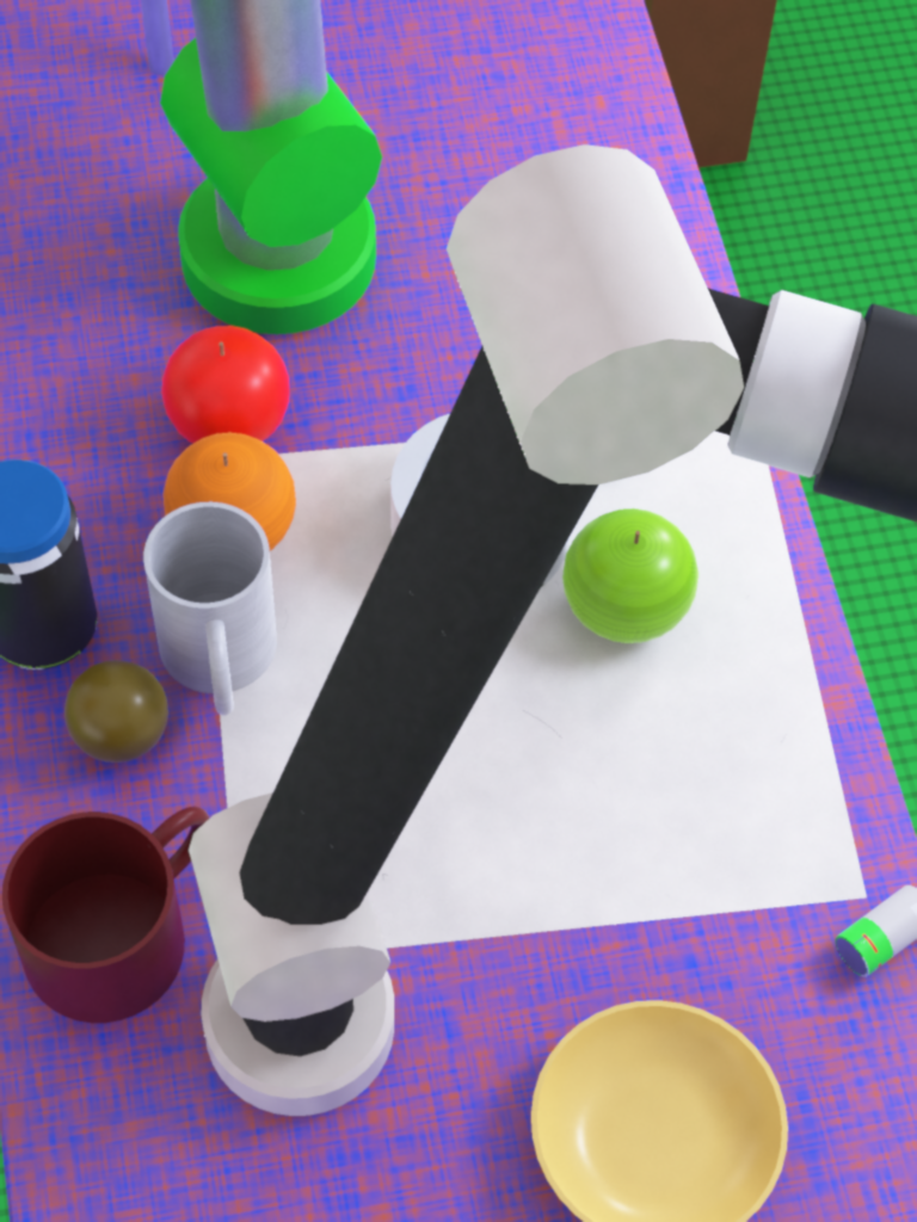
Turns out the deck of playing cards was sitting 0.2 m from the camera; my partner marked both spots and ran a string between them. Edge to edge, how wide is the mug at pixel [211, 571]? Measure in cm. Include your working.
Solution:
Depth ≈ 129.6 cm
Opposite edges: (152, 614), (273, 603)
Span in the image = √((273 - 152)² + (614 - 603)²) = 121 px
Focal length ≈ 2360 px
Physical span = depth × span in the image / focal length = 129.6 × 121 / 2360 = 6.6 cm
